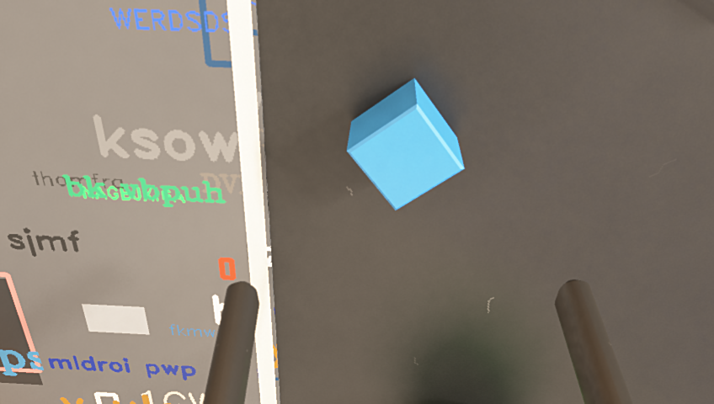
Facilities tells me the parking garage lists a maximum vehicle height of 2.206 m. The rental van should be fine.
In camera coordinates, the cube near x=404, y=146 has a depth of 0.171 m.
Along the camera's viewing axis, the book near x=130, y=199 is 0.173 m out.
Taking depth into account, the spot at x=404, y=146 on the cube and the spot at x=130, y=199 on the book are 0.082 m apart.
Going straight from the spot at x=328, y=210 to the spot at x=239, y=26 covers 0.074 m.
